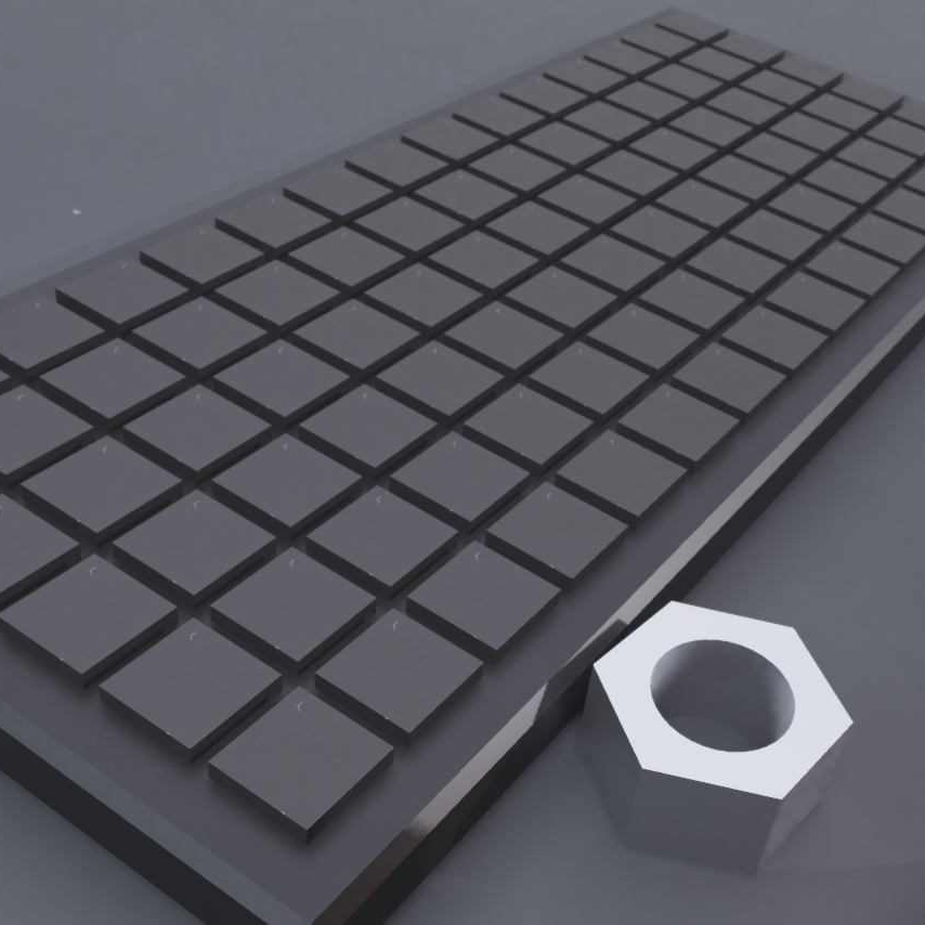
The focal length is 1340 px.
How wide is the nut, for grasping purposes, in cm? 3.6 cm
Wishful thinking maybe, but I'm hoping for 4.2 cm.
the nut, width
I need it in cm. 3.6 cm
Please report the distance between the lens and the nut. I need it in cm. 17.4 cm
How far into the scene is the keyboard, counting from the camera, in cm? 22.2 cm
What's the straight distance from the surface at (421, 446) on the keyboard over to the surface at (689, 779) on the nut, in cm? 7.8 cm
